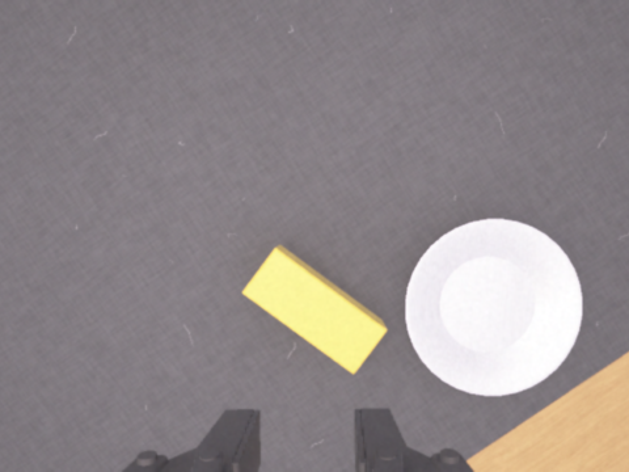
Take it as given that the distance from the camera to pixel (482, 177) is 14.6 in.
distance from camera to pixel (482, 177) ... 14.6 in
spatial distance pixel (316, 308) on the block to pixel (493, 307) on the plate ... 5.6 in
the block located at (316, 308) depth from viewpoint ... 13.5 in
